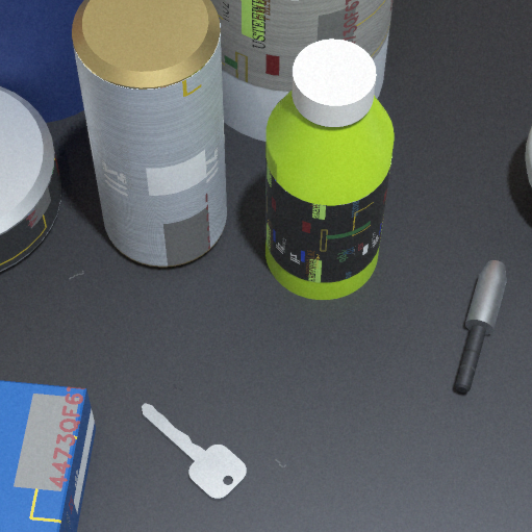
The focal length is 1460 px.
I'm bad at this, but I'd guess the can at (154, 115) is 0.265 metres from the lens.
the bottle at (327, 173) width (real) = 0.047 metres
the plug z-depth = 0.604 metres
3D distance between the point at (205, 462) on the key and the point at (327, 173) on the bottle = 0.127 metres
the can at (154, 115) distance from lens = 0.525 metres
